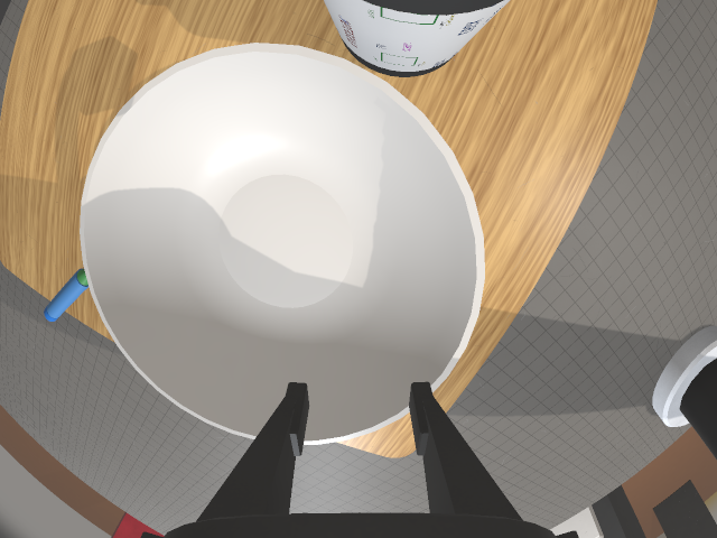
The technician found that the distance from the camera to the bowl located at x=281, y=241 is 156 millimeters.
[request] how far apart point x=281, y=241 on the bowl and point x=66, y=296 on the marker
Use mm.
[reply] Straight line: 154 millimeters.
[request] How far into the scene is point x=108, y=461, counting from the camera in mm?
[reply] 260 millimeters.
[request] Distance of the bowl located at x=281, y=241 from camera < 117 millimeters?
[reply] No.
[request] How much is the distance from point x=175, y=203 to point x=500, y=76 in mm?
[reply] 152 millimeters
